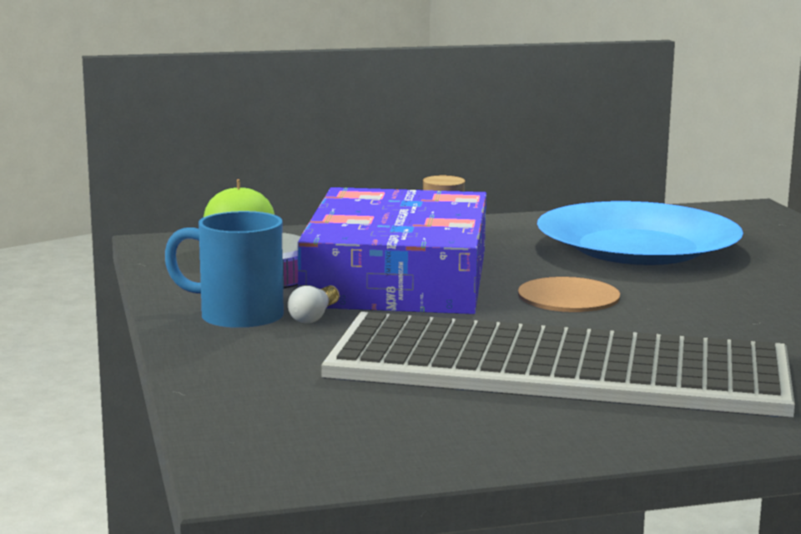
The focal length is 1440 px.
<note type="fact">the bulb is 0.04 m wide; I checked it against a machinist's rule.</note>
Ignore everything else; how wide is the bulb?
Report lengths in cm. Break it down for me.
True size = 4.0 cm (from the question)
Answer: 4.0 cm
